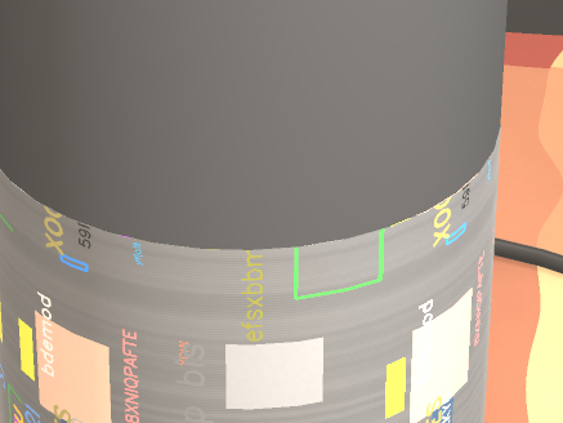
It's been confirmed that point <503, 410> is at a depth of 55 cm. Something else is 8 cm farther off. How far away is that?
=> 63 cm
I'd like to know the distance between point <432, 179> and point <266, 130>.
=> 2.8 cm
